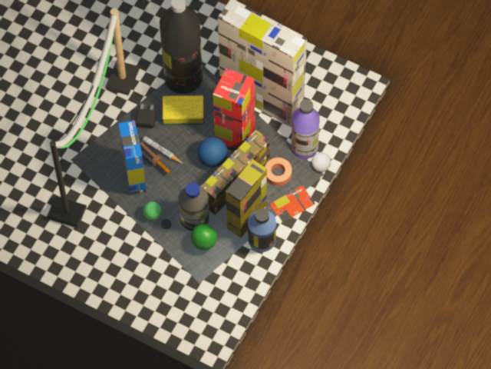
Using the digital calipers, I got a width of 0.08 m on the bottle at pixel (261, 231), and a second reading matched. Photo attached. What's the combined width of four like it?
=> 0.32 m.
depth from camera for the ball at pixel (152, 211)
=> 5.64 m.
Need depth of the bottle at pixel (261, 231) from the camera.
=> 5.52 m.
